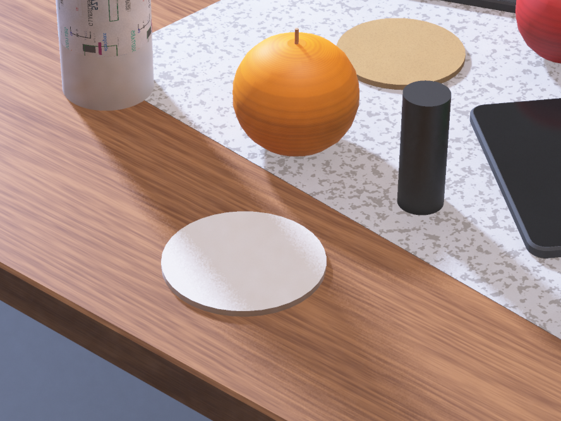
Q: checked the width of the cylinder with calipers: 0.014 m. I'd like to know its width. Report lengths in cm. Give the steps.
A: Real span = 1.4 cm (given)
No estimate is needed, so the answer is 1.4 cm.
